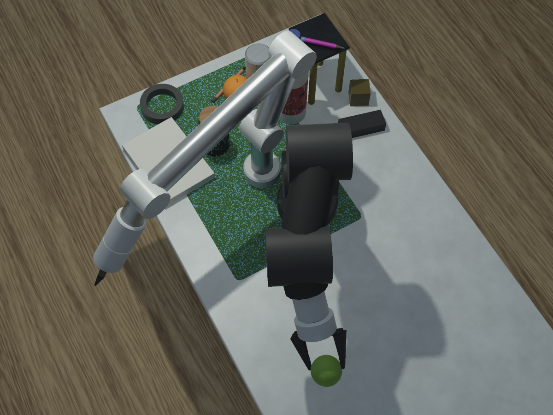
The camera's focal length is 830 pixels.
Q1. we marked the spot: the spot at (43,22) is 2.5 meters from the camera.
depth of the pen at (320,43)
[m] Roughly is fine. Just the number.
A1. 1.5

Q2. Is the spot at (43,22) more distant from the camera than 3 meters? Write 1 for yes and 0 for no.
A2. 0

